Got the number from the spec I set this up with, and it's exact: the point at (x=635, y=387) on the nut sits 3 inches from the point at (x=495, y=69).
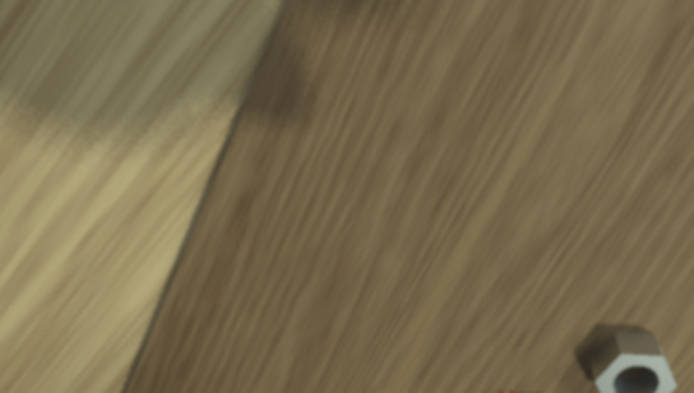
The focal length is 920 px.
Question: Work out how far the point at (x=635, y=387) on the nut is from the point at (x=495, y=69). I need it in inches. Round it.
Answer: Straight line: 3 inches.

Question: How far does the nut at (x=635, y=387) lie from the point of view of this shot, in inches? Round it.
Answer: 7 inches.

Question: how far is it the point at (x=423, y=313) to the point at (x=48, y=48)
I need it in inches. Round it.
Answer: It comes to 3 inches.

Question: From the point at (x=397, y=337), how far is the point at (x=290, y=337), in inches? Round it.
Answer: Straight line: 1 inch.

